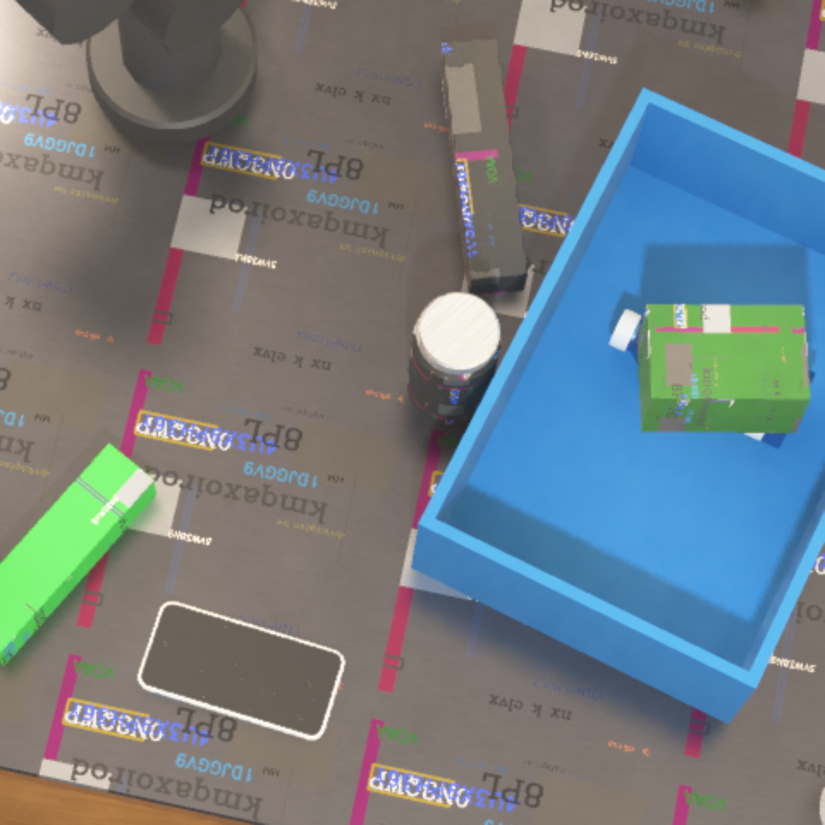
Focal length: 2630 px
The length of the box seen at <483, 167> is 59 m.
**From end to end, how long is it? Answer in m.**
That 59 m doesn't fit this picture. I'd estimate 0.2 m.

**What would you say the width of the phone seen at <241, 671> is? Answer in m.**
0.07 m.

